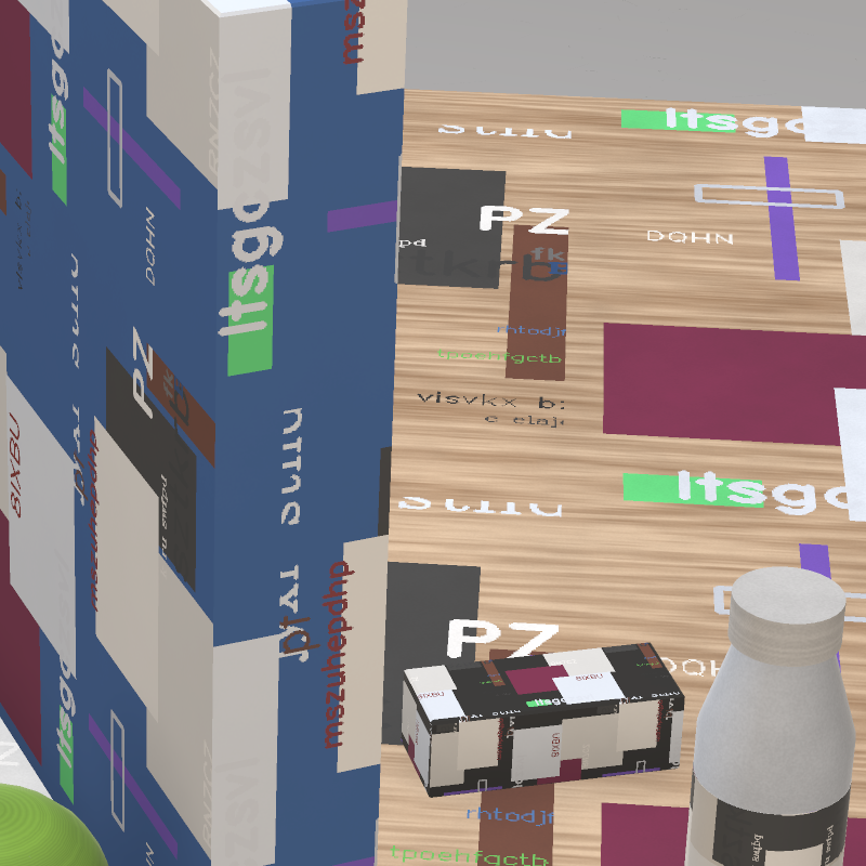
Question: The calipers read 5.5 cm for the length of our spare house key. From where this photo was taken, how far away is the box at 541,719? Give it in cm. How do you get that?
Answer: Actual size ≈ 8.7 cm
Opposite edges: (402, 735), (683, 704)
Apparent size = √((683 - 402)² + (735 - 704)²) = 283 px
Focal length ≈ 3670 px
Depth = focal length × actual size / apparent size = 3670 × 8.7 / 283 = 112.8 cm
